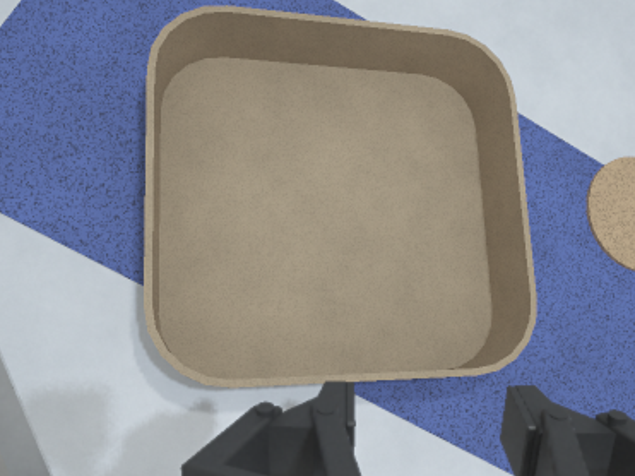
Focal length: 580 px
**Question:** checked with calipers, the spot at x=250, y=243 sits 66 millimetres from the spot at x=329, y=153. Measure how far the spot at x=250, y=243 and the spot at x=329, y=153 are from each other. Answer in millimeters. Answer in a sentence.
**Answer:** It comes to 66 millimetres.

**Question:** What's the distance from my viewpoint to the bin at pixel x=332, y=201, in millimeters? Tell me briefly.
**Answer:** 309 millimetres.

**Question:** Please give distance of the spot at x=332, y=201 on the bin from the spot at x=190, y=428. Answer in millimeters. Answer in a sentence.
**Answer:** It comes to 134 millimetres.

